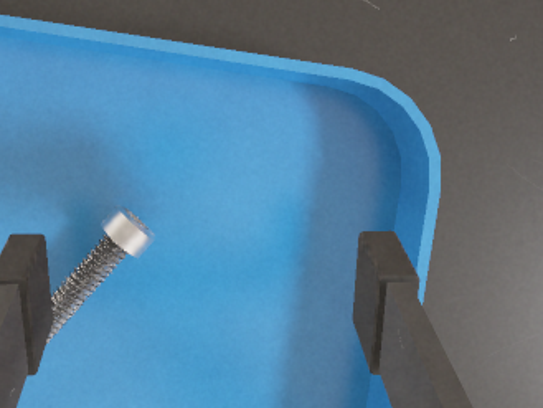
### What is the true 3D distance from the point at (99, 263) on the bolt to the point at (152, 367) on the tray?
Roughly 1.6 inches.

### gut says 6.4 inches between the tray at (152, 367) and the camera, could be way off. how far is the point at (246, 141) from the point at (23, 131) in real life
Roughly 2.7 inches.

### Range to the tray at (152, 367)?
Roughly 9.5 inches.

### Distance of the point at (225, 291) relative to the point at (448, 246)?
Roughly 2.9 inches.

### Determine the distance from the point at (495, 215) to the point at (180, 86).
Roughly 4.3 inches.

